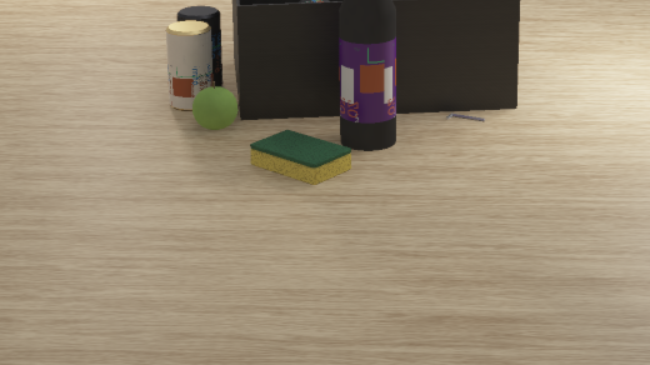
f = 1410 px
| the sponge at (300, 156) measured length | 0.4 ft |
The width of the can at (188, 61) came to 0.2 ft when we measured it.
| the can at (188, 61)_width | 0.2 ft |
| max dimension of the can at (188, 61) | 0.4 ft |
